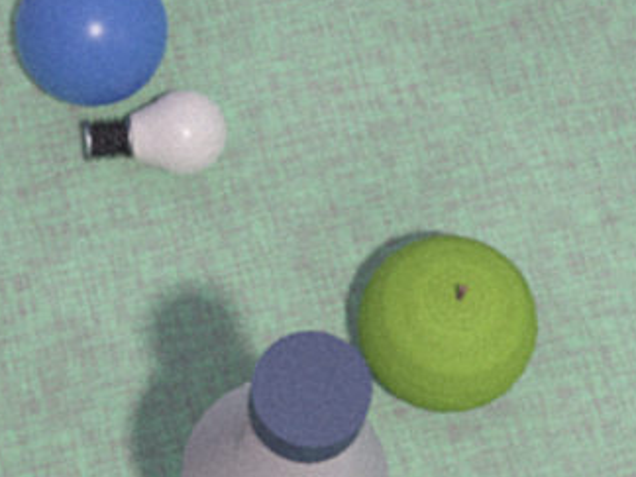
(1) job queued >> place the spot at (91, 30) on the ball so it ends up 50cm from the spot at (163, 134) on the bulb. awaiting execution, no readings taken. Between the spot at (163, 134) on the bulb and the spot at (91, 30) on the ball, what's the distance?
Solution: 5cm
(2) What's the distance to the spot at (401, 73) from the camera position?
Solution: 80cm
